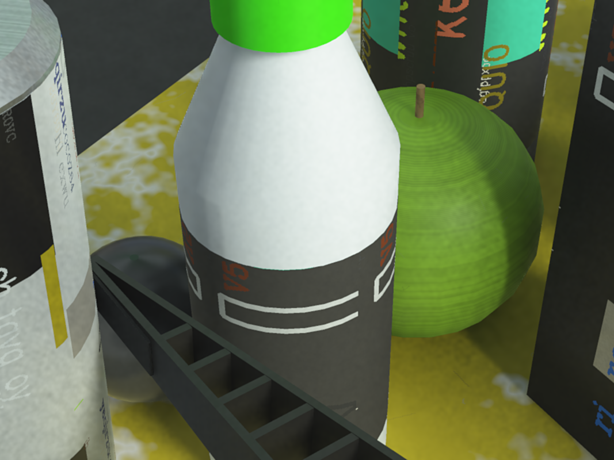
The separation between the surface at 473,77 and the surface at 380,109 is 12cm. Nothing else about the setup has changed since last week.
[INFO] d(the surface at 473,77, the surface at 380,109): 12cm
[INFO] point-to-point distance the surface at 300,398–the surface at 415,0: 18cm
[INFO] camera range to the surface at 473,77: 34cm
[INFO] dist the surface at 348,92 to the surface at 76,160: 6cm
